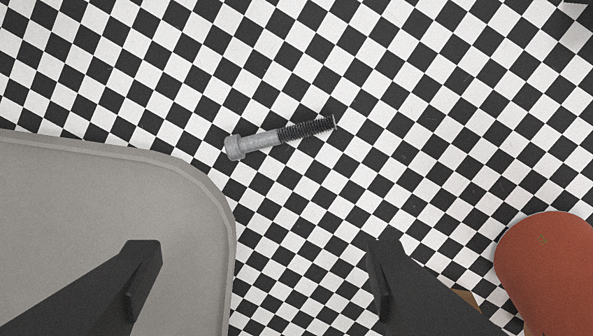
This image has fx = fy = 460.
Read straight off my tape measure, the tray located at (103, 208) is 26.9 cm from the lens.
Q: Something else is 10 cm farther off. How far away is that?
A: 36.9 cm
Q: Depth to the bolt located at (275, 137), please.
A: 24 cm
